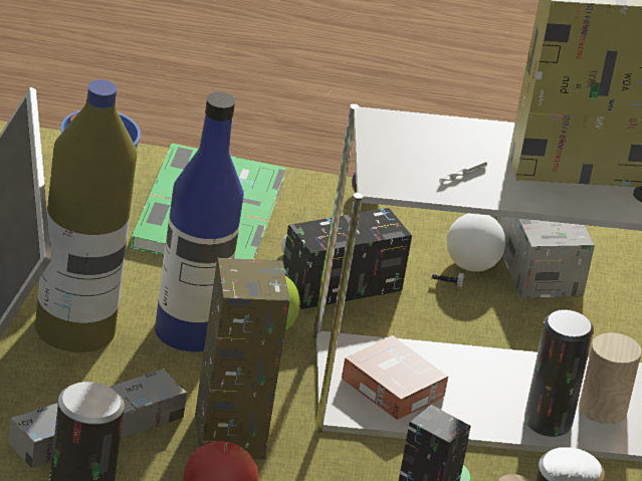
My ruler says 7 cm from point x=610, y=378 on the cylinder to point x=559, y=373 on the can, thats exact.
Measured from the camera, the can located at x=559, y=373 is 327 cm away.
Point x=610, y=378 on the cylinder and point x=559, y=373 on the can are 7 cm apart.
